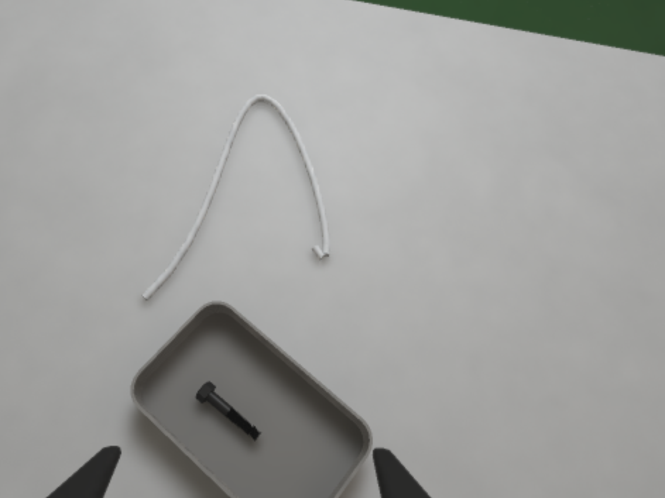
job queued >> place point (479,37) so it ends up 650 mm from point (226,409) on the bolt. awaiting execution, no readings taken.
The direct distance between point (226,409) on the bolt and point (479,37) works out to 423 mm.
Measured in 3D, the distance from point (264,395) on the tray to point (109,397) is 107 mm.
